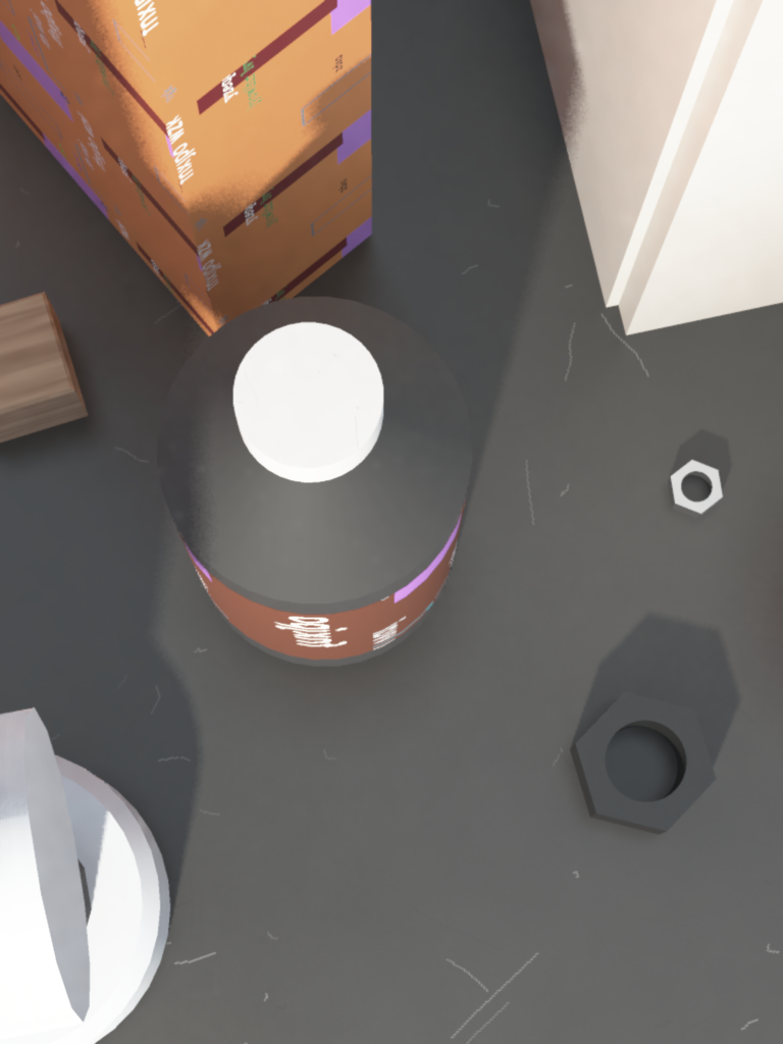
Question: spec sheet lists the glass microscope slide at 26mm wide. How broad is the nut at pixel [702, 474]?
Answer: About 16mm

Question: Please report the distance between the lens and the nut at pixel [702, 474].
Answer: About 583mm

